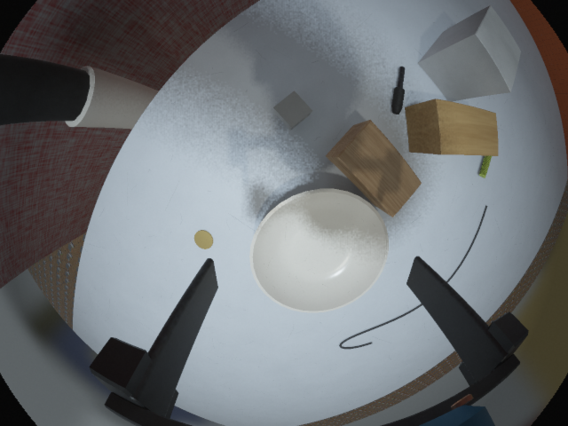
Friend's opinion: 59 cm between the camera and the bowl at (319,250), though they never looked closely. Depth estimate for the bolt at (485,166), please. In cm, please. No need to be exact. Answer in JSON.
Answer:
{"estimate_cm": 18}
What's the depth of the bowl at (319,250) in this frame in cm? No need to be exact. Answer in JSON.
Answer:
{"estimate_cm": 22}
